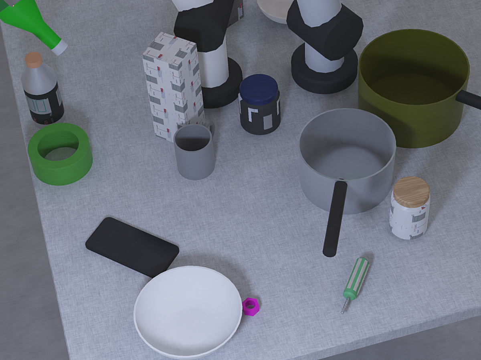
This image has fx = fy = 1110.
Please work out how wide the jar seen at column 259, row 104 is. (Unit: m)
0.07 m
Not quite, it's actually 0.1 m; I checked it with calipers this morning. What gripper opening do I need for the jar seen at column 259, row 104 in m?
0.1 m
